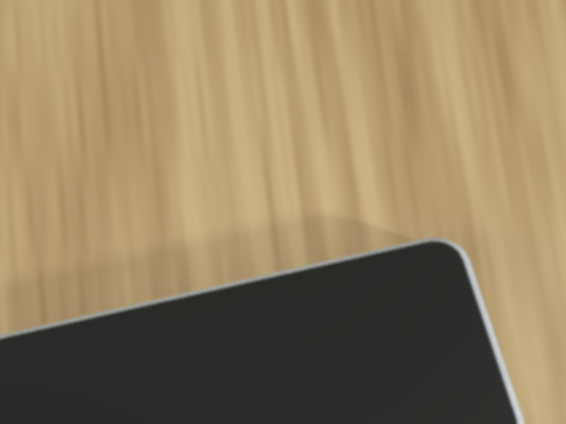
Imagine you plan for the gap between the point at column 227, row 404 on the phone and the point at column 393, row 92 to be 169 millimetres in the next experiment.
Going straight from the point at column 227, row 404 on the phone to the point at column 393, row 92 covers 118 millimetres.
